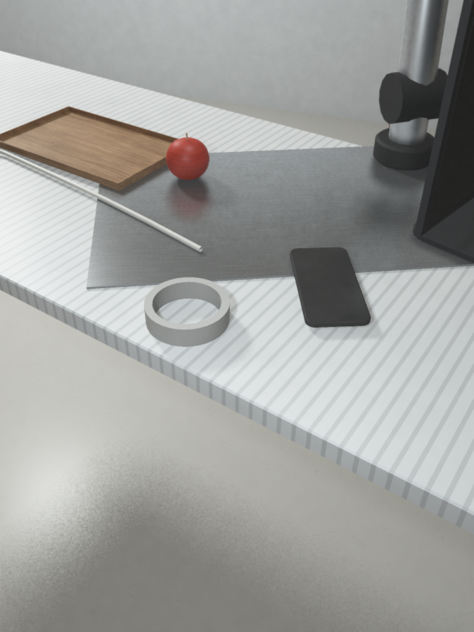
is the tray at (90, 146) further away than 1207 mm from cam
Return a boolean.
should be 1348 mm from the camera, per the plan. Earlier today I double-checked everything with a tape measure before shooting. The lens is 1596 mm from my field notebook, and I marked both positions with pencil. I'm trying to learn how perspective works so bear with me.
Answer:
False.
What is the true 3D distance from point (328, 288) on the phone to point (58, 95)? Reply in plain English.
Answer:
The straight-line distance between point (328, 288) on the phone and point (58, 95) is 811 mm.
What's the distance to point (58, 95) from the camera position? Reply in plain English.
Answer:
The distance from the camera to point (58, 95) is 1254 mm.
